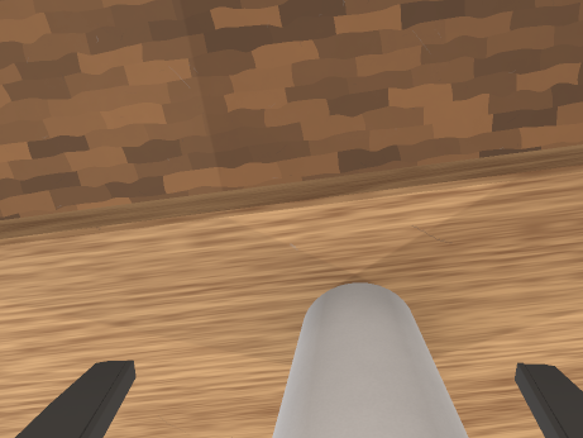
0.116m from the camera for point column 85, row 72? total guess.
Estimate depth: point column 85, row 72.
about 0.855m
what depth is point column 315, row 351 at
about 0.176m
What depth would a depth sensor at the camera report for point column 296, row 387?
about 0.164m
